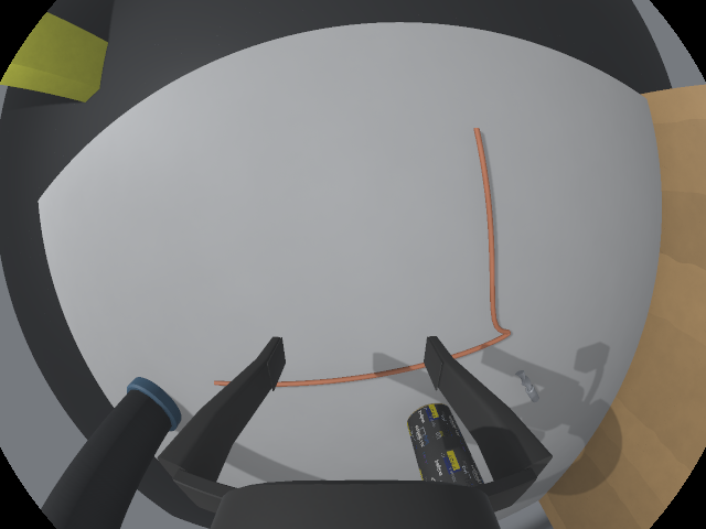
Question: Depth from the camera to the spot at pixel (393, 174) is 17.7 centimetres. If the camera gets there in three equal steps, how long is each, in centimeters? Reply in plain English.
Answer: That would be 5.9 centimeters.

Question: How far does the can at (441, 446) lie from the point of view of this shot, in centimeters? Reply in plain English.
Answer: 17.5 centimeters from the camera.

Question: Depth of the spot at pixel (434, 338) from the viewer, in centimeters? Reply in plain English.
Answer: 15 centimeters from the camera.

